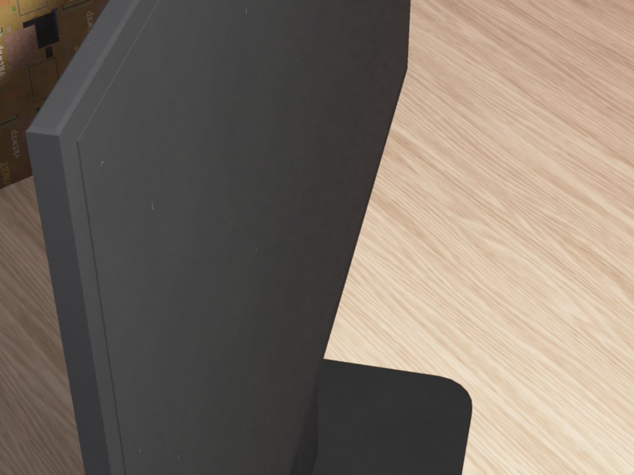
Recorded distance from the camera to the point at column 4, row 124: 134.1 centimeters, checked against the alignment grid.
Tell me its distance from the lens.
134.1 centimeters
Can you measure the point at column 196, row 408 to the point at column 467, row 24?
108.7 centimeters
